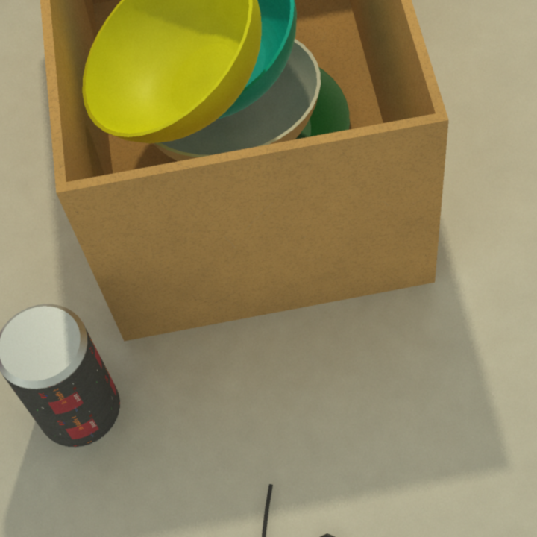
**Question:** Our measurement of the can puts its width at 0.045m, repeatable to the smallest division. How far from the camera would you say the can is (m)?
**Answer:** 0.55

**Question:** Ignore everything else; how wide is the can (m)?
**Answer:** 0.045

